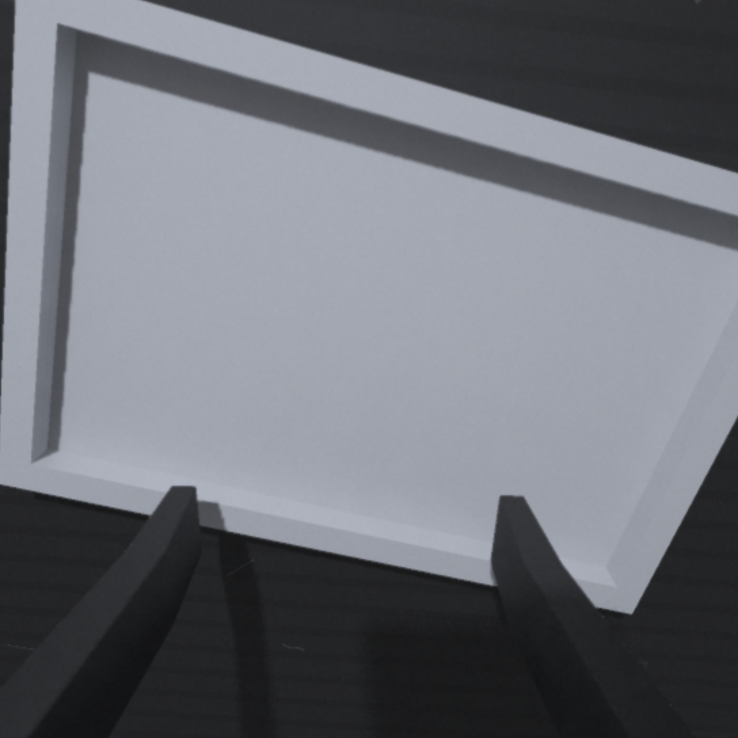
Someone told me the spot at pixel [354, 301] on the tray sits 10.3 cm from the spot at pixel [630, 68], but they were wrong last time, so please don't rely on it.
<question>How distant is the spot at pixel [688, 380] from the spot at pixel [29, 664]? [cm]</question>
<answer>15.4 cm.</answer>
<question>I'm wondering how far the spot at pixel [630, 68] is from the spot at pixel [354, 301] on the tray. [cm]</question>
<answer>7.9 cm.</answer>
